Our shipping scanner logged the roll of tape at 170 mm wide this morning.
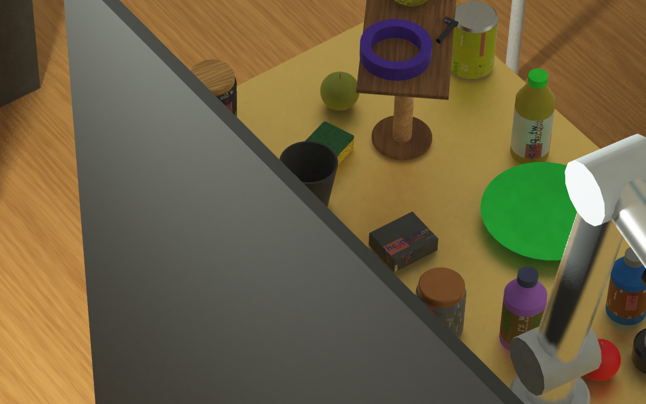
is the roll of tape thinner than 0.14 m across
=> No
